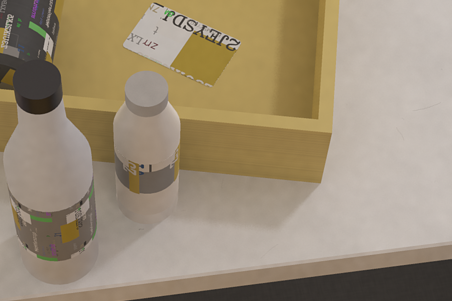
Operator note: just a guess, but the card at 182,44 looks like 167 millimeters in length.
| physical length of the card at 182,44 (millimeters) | 85 |
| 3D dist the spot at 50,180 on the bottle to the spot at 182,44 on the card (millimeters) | 277 |
